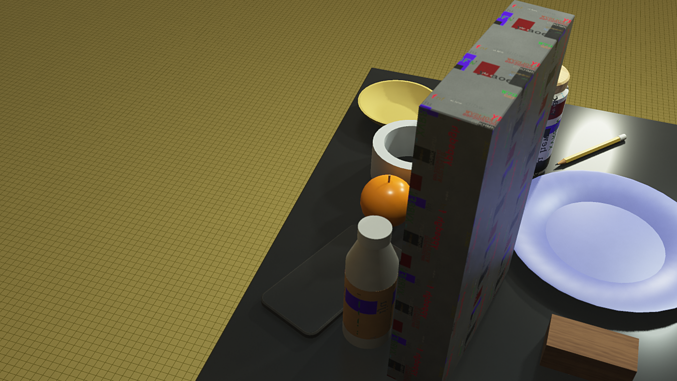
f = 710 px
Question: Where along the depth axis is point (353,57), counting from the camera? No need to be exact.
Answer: 266 cm

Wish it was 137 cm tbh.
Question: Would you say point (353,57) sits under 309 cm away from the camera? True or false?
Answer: true

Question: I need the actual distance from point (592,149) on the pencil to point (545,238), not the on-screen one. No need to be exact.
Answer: 20 cm

